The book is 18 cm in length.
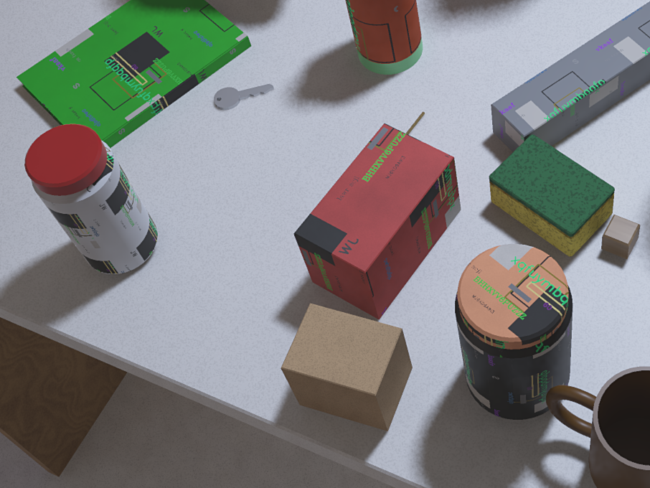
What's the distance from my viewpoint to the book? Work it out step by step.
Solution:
Physical size = 18.0 cm (from the question)
Endpoints: (54, 118), (211, 5)
Size in the image = √((211 - 54)² + (118 - 5)²) = 193 px
Focal length ≈ 1060 px
Depth = focal length · physical size / size in the image = 1060 · 18.0 / 193 = 98.9 cm
